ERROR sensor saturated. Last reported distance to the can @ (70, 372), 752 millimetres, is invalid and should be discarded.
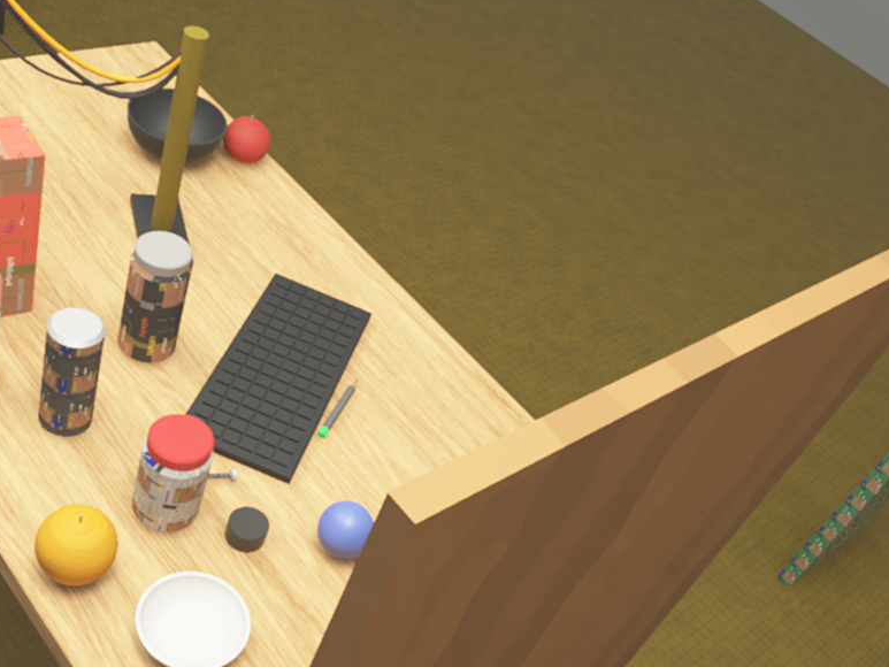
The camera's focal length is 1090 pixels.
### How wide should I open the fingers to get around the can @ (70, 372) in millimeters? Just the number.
51

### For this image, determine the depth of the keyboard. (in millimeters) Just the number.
1210

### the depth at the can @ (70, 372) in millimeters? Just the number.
1020

